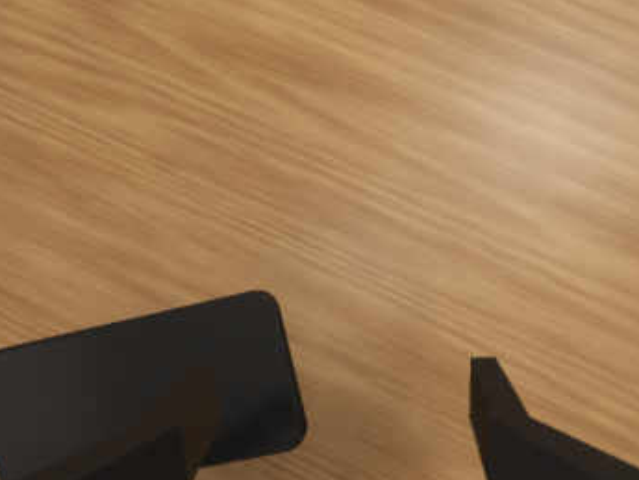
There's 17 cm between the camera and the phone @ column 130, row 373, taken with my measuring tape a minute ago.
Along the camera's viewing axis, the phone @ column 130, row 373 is 17 cm out.
